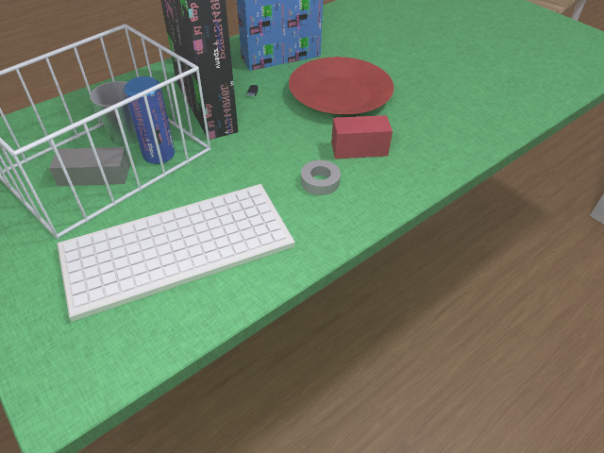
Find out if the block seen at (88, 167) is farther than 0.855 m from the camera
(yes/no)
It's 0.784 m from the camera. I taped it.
no
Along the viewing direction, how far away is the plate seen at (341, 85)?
1.014 m
